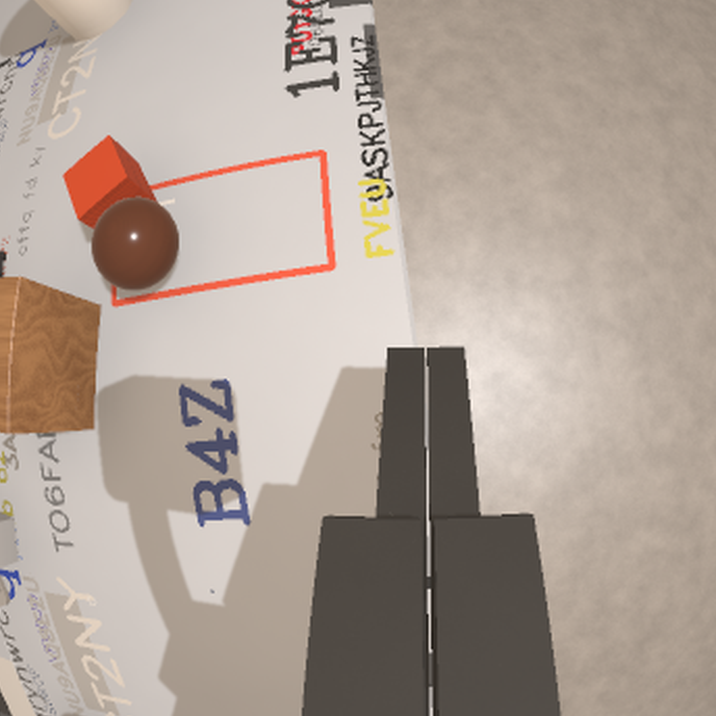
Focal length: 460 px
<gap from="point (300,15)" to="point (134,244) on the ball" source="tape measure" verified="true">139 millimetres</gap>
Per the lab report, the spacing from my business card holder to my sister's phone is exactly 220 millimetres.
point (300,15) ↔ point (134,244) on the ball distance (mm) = 139
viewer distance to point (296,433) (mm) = 164
